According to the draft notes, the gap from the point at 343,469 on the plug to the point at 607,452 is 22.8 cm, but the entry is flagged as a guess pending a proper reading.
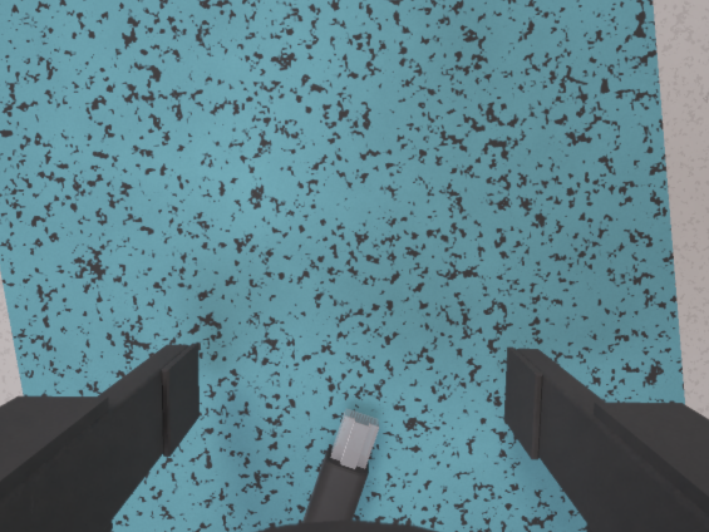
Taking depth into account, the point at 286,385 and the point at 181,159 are 8.3 cm apart.
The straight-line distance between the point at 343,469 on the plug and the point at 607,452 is 9.1 cm.
